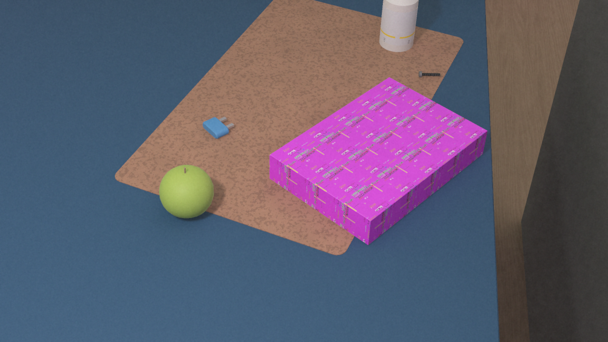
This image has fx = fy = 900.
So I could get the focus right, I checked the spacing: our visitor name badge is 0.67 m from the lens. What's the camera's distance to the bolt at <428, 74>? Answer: 1.69 m
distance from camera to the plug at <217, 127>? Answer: 1.54 m
